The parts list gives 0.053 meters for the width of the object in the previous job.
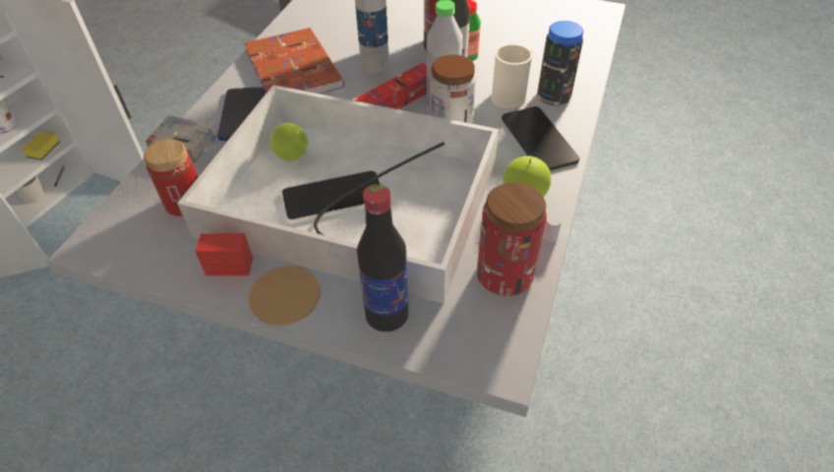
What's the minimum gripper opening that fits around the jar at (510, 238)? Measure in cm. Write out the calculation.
Depth: about 79.0 cm
Edge pixels: (480, 236), (541, 242)
Apparent span = sqrt((541 - 480)^2 + (242 - 236)^2) = 61 px
Focal length: about 620 px
Actual span = depth * apparent span / focal length = 79.0 * 61 / 620 = 7.8 cm
